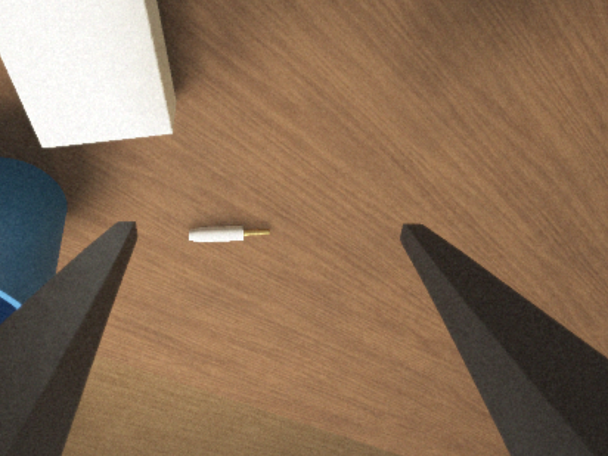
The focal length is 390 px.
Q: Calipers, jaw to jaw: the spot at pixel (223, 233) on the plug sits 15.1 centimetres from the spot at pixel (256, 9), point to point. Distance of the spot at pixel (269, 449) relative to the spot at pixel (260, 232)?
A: I get 264.9 centimetres.
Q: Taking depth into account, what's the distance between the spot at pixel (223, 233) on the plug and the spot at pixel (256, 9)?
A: I'll go with the given 15.1 centimetres.
